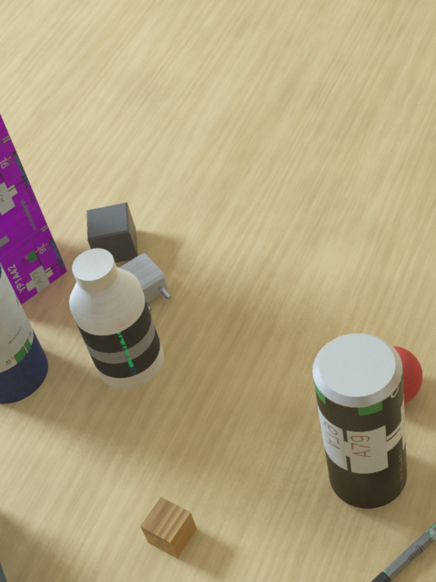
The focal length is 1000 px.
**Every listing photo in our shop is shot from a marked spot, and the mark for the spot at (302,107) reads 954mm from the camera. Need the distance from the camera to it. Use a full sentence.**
The spot at (302,107) sits 954mm from the camera.

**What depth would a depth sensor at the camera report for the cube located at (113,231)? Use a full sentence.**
The z-distance from the camera to the cube located at (113,231) is 838mm.

